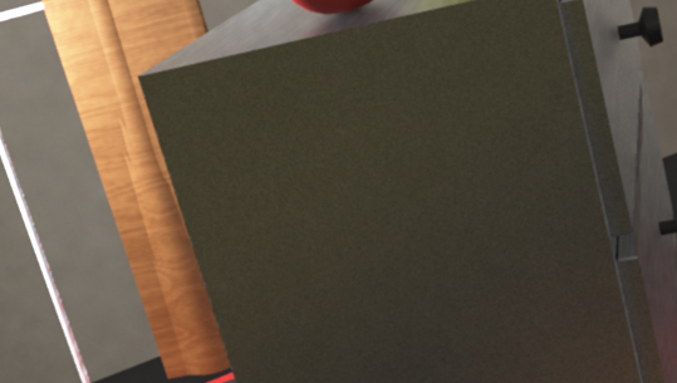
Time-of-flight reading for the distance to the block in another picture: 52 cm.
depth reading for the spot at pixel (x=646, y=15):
82 cm
